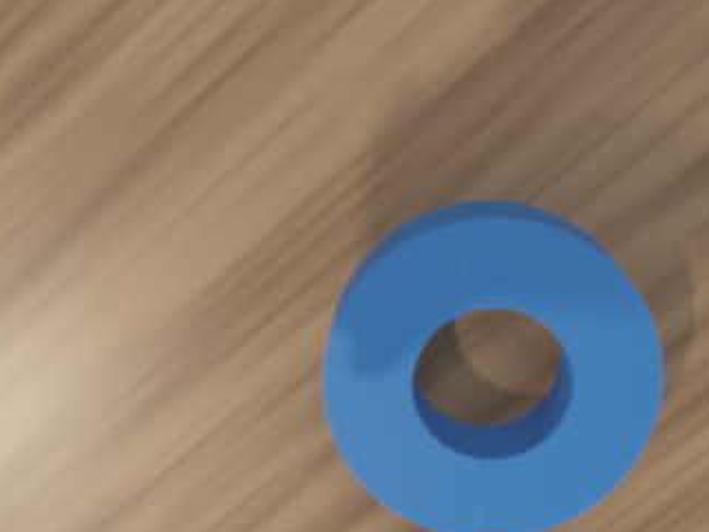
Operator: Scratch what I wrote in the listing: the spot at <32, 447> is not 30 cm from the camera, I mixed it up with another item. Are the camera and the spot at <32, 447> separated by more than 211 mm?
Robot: yes
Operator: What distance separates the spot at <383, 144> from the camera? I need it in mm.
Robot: 234 mm
